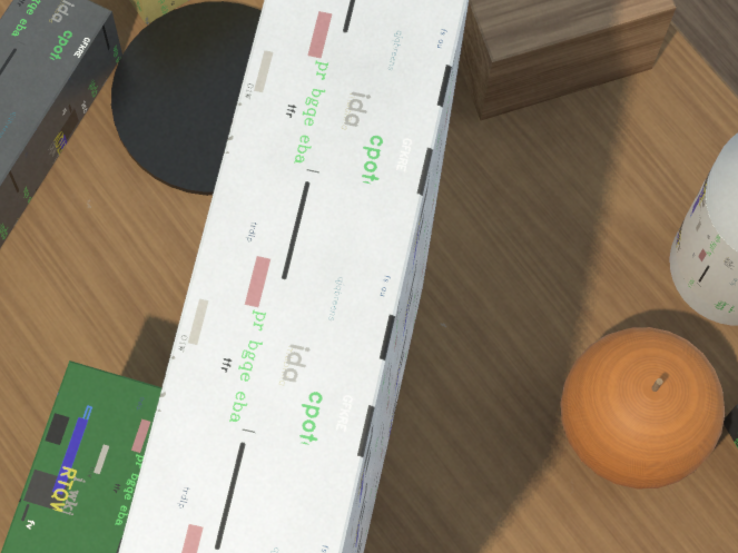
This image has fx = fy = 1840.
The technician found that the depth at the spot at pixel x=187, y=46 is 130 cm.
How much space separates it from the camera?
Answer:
130 cm
